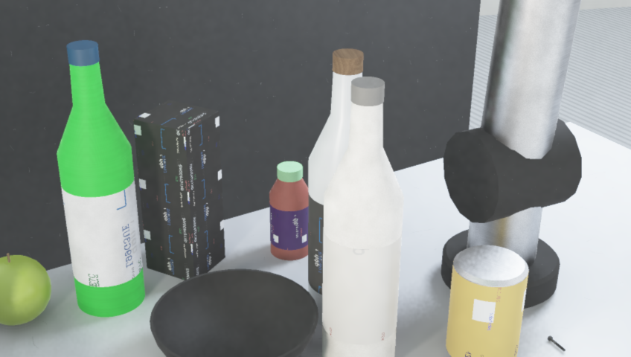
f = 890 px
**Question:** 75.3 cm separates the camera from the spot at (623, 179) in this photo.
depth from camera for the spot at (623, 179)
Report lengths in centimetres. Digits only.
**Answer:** 75.3

